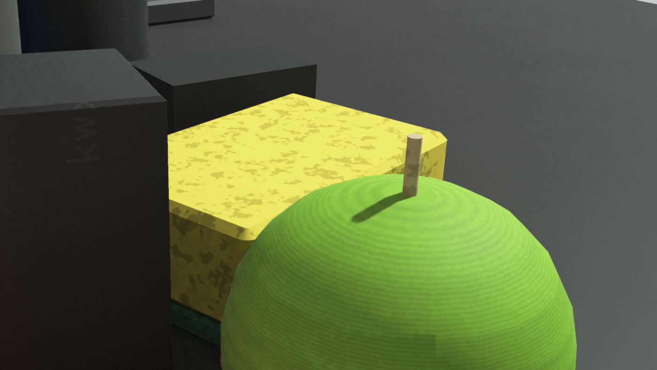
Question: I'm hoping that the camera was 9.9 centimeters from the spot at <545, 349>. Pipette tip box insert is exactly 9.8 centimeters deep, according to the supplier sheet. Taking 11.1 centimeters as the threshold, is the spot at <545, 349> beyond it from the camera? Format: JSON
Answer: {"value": true}

